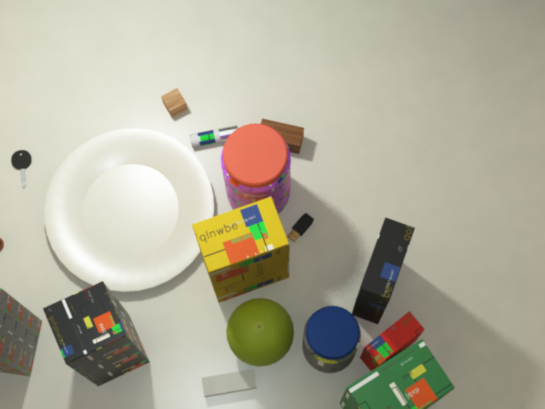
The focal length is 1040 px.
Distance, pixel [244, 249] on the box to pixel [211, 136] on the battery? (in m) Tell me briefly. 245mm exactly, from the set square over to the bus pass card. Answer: Between pixel [244, 249] on the box and pixel [211, 136] on the battery, the distance is 0.255 m.
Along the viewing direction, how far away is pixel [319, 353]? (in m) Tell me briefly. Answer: The distance between the lens and pixel [319, 353] is 1.2 m.
